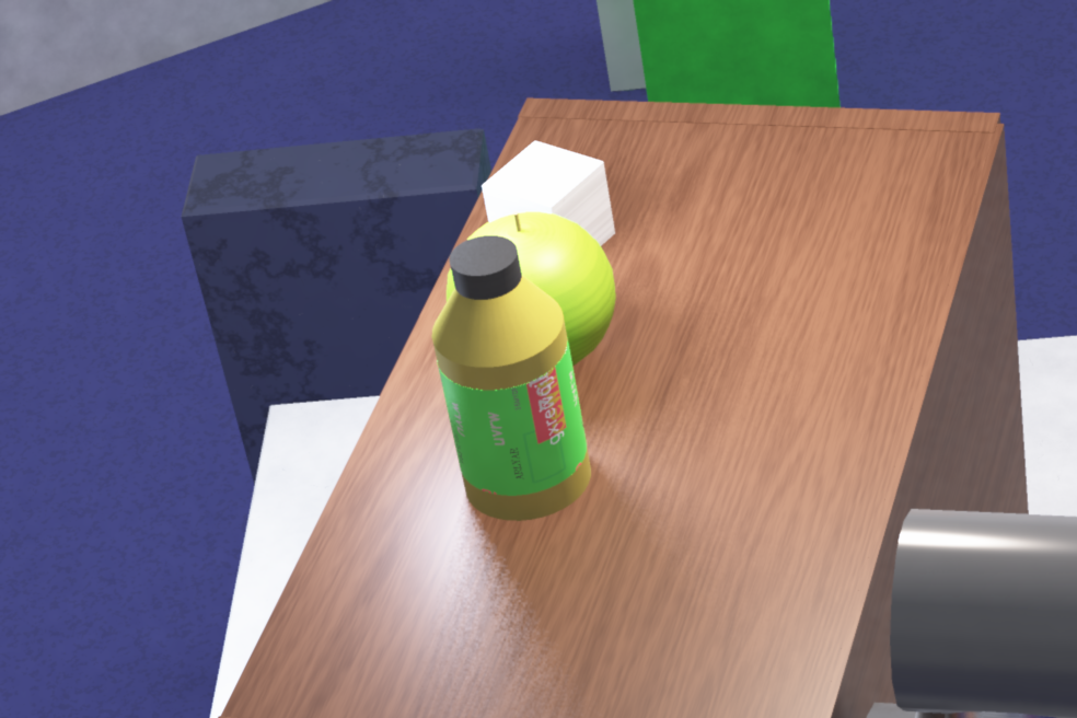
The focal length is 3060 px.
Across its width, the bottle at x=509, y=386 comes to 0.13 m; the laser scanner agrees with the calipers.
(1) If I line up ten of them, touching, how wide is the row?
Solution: 1.3 m
